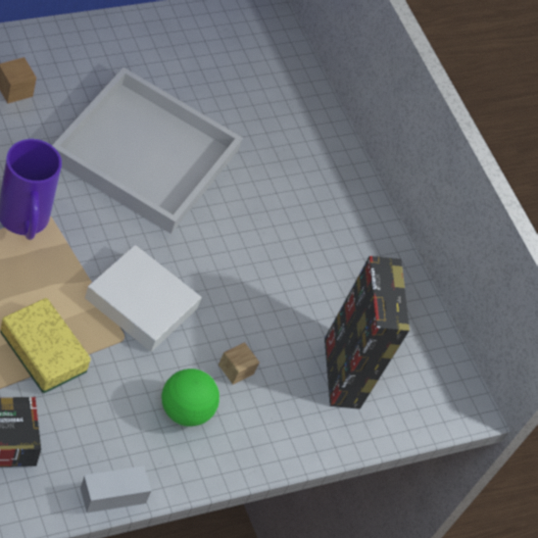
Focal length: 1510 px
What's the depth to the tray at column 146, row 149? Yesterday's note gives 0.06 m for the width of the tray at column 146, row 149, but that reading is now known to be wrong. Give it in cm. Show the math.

Physical size ≈ 19.0 cm
Endpoints: (84, 111), (208, 187)
Apparent size = √((208 - 84)² + (187 - 111)²) = 145 px
Distance from the camera = focal length · physical size / apparent size = 1510 · 19.0 / 145 = 197.9 cm
